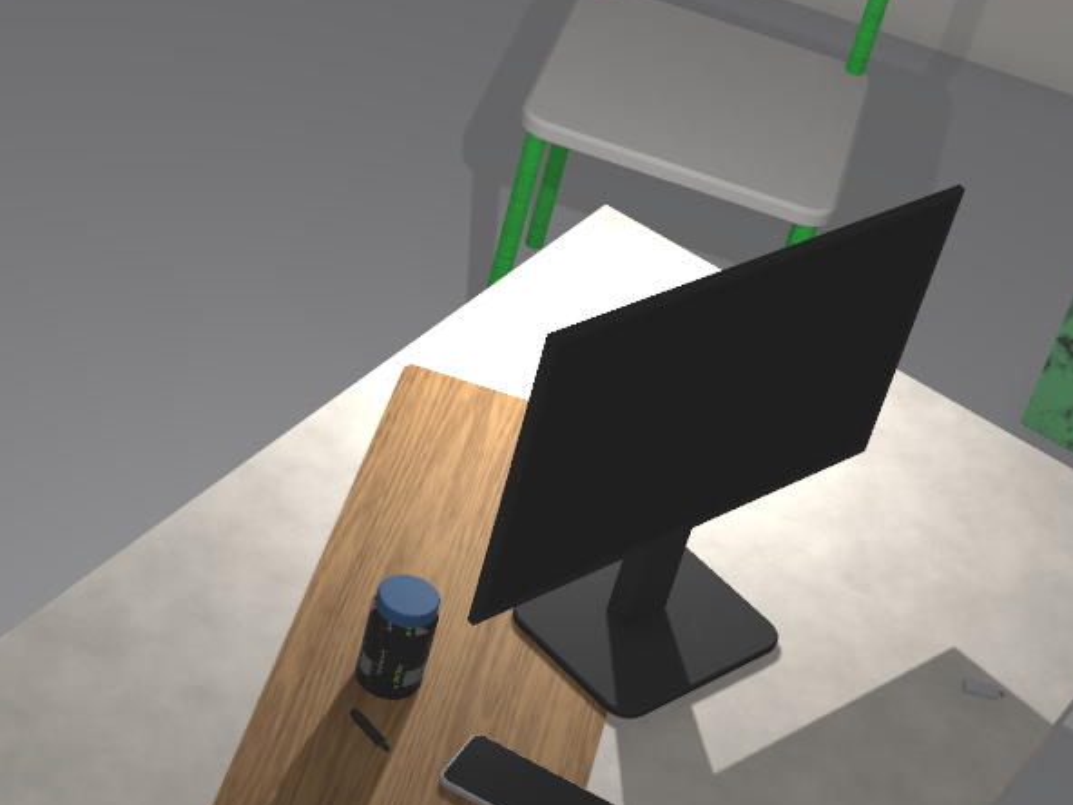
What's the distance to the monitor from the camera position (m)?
about 2.45 m
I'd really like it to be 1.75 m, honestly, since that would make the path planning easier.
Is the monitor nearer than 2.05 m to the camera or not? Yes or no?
no
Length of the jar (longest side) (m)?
about 0.11 m
